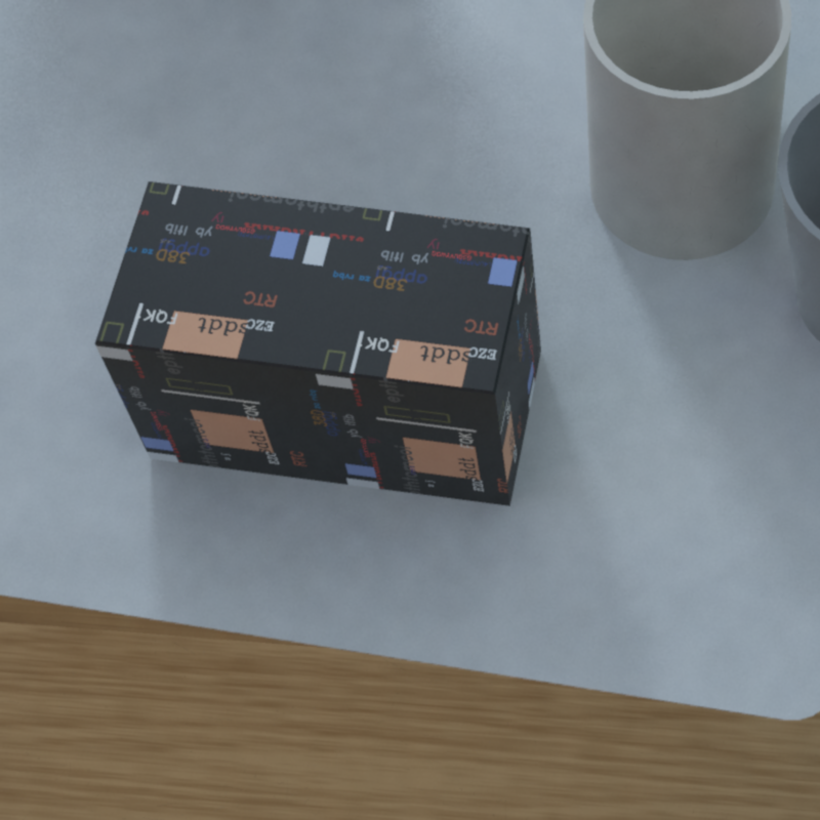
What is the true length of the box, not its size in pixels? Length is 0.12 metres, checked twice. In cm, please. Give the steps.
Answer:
True size: about 12.0 cm (your figure)
There's nothing to calculate: the length is 12.0 cm.
